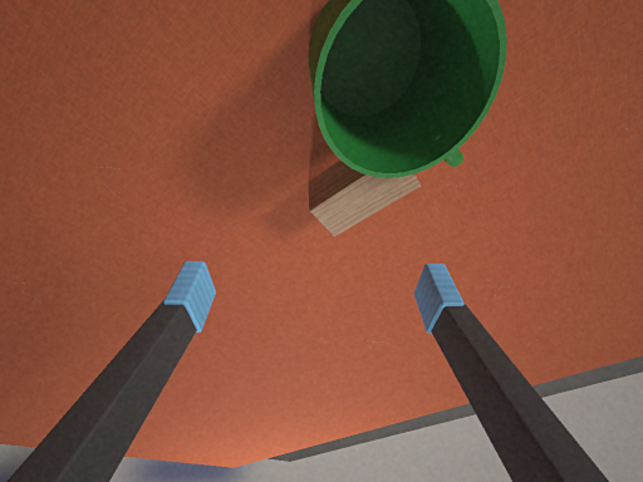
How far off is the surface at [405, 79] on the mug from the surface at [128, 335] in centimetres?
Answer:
roughly 54.7 cm
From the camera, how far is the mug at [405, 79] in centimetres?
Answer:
Roughly 21.8 cm.
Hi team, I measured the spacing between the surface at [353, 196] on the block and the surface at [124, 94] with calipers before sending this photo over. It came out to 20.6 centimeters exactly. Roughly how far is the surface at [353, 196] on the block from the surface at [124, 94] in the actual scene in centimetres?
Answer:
20.6 cm
